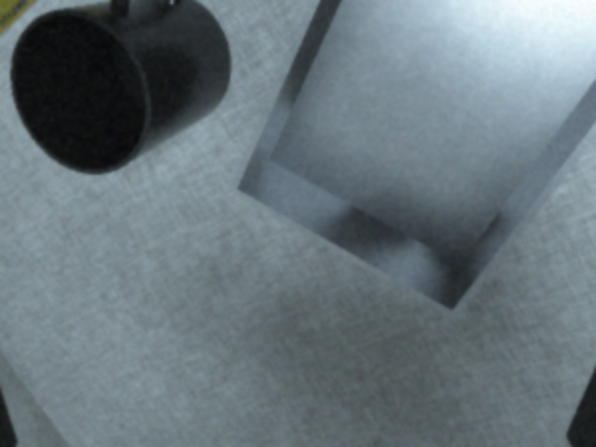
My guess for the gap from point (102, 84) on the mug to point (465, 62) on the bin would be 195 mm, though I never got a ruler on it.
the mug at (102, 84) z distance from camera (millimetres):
407
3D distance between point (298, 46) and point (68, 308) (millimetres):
340
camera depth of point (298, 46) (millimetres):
326
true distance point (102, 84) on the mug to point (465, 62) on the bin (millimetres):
229
